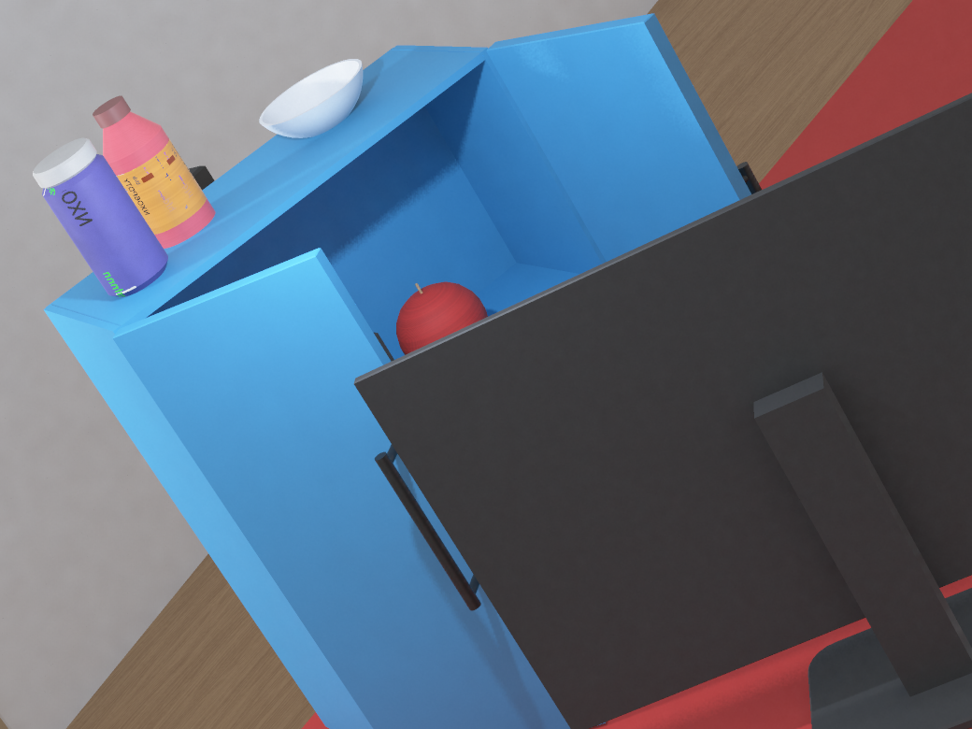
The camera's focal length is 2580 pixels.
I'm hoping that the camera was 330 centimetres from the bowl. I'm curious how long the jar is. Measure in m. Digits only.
0.13
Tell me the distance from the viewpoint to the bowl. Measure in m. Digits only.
2.31
